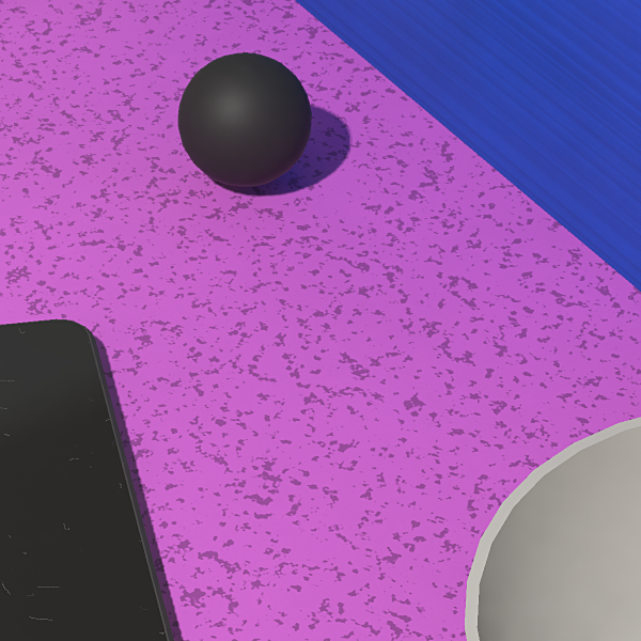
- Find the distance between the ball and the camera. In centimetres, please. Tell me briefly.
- The depth is 79.6 centimetres.
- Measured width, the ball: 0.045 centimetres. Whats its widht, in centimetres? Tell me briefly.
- It looks closer to 4 centimetres, so I'd double-check that 0.045 centimetres.
